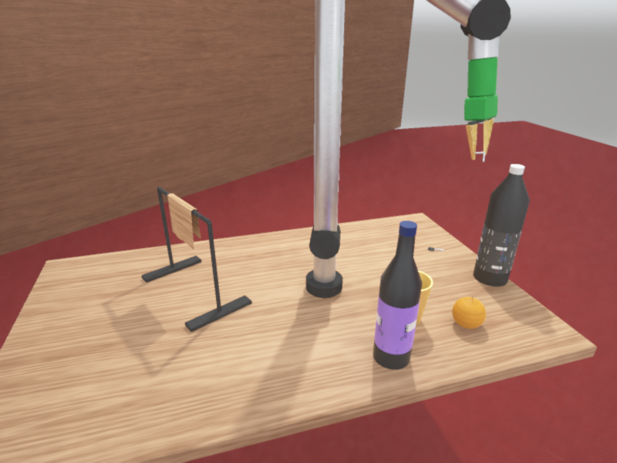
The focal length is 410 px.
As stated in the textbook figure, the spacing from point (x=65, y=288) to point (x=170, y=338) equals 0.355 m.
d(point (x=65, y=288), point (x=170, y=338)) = 0.355 m
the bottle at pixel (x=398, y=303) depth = 0.715 m
